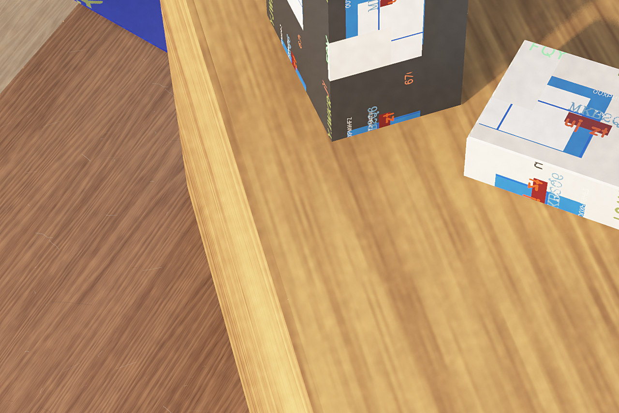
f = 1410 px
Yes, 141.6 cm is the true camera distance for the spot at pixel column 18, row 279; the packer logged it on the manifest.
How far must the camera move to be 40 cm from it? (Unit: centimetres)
101.6 cm

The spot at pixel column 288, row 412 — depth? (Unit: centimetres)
about 94.4 cm

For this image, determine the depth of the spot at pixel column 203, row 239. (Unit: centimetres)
about 141.2 cm

